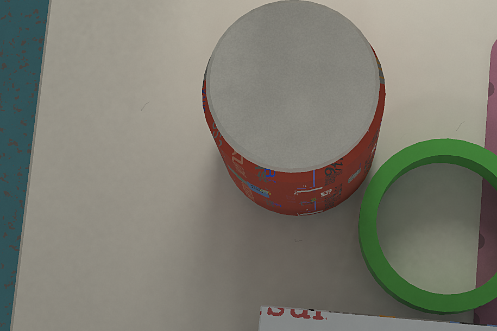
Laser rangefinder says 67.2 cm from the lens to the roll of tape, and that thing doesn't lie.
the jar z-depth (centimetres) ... 56.4
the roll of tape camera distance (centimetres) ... 67.2
